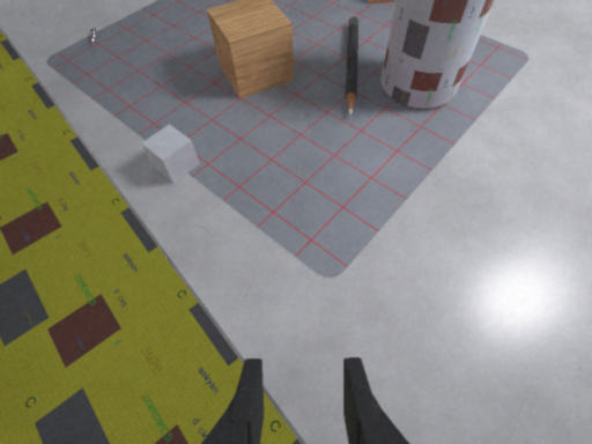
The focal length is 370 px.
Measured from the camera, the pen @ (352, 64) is 0.333 meters away.
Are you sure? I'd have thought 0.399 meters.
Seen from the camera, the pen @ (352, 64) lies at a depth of 0.333 meters.
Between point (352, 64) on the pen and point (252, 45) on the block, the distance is 0.094 meters.
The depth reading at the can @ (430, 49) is 0.266 meters.
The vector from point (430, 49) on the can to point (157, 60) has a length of 0.254 meters.
